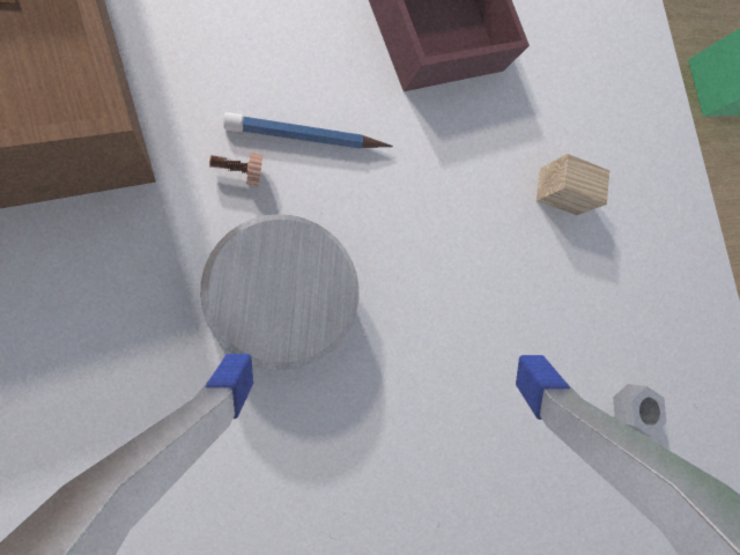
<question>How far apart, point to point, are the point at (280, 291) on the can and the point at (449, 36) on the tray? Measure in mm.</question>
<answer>241</answer>
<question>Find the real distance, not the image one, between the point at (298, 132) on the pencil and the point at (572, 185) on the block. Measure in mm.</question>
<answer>197</answer>
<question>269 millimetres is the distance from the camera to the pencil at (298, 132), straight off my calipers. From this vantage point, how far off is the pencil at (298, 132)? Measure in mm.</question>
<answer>269</answer>
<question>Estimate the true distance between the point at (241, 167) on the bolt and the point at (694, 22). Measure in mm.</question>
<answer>2463</answer>
